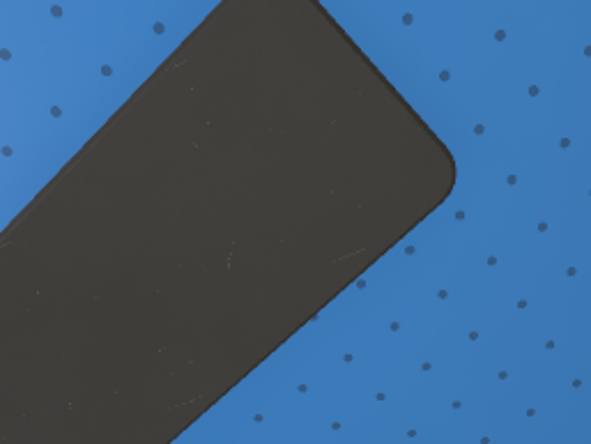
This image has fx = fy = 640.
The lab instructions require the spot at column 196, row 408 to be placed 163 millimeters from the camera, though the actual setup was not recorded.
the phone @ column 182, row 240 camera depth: 174 millimeters
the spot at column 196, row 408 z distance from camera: 189 millimeters
